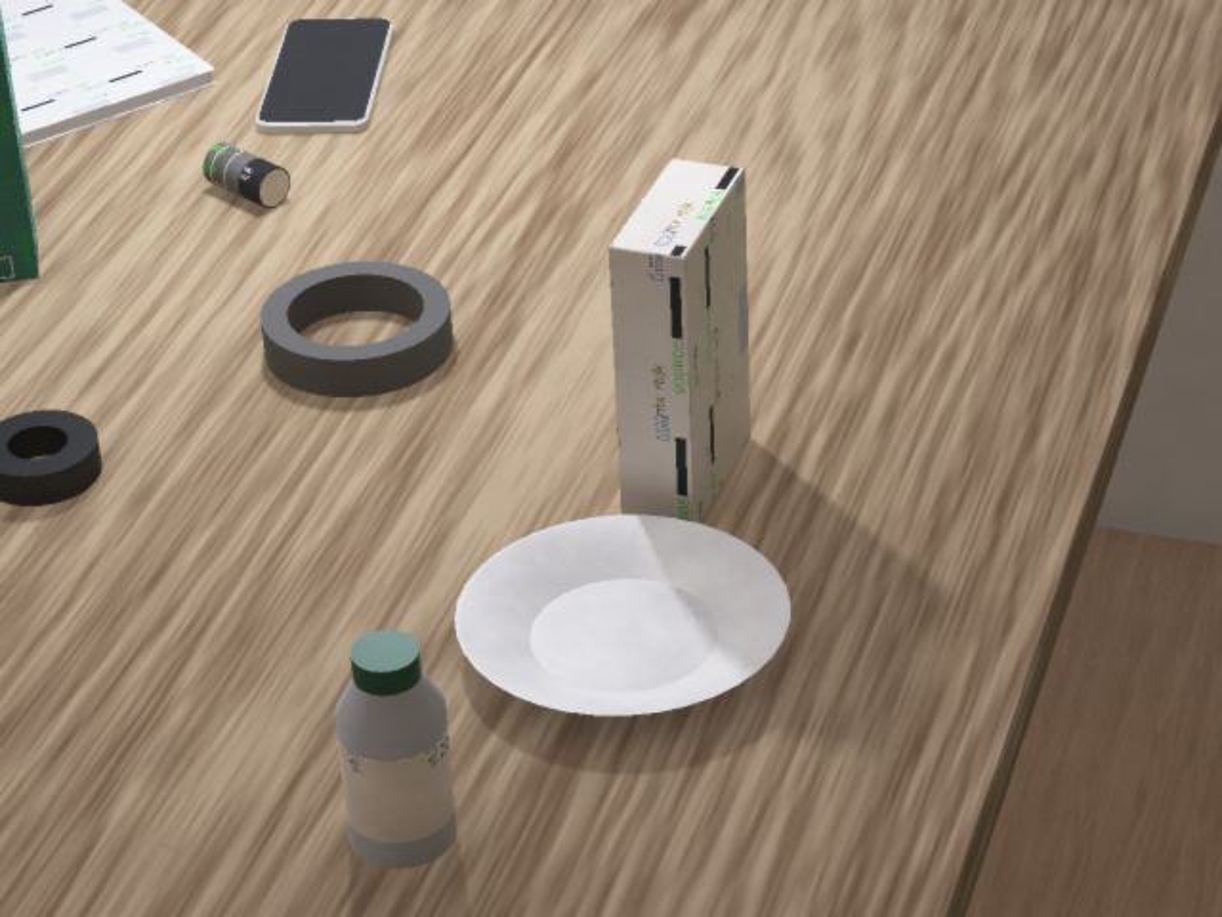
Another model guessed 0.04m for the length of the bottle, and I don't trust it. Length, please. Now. about 0.11m
